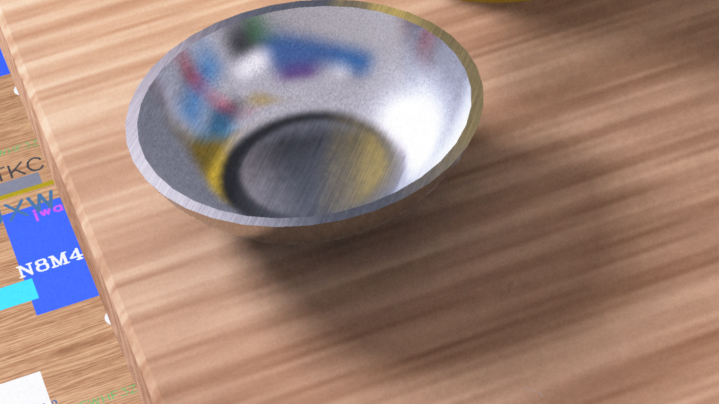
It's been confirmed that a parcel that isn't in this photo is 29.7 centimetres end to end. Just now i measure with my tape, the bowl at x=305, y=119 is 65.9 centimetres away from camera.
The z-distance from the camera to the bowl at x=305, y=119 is 65.9 centimetres.
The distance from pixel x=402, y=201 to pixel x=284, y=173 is 6.8 centimetres.
